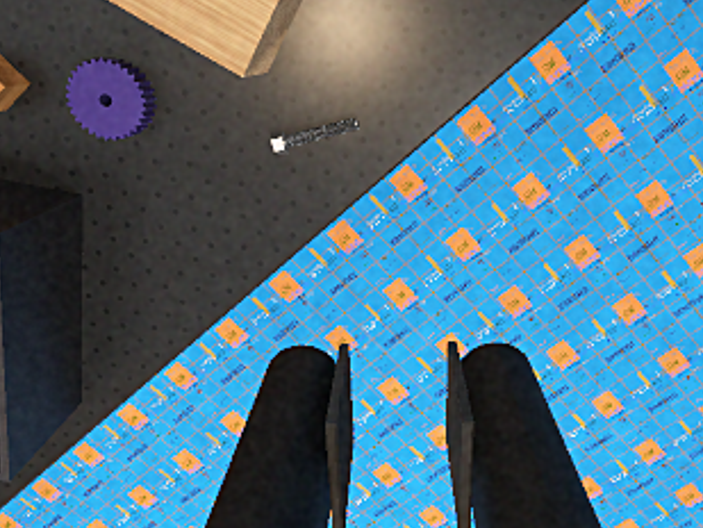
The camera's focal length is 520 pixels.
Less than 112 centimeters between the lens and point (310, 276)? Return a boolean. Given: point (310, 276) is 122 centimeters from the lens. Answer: false
